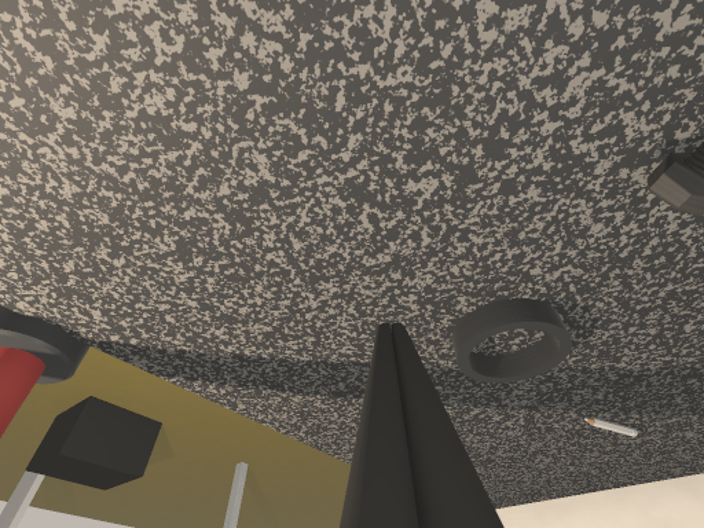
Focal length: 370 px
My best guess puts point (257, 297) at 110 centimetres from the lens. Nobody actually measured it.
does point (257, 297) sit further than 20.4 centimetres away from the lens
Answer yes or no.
Yes
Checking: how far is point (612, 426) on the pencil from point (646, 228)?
32.6 centimetres
